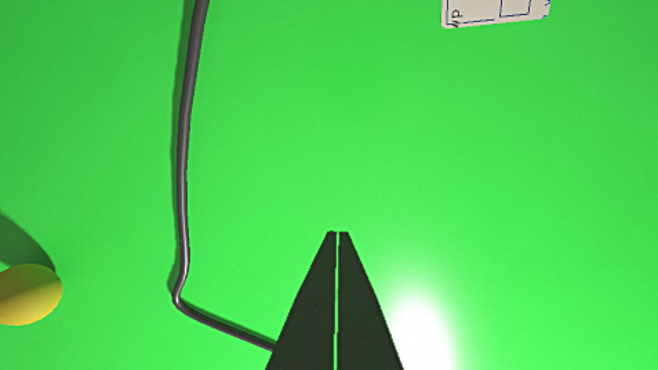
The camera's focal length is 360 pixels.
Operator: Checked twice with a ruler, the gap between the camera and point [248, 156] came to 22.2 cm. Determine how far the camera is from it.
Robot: 22.2 cm.
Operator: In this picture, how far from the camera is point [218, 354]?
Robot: Around 31.4 cm.
